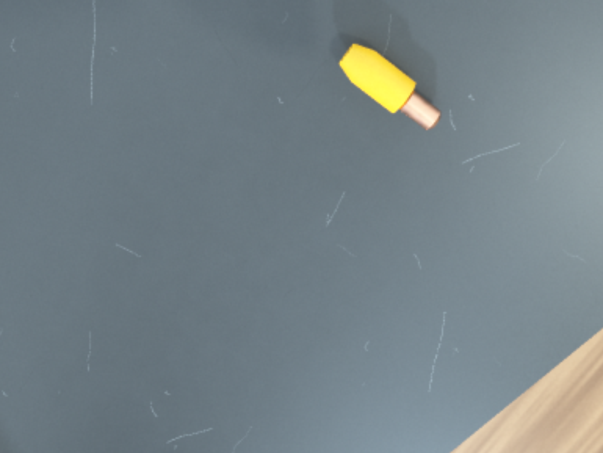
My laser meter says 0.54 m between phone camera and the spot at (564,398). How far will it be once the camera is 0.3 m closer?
0.24 m

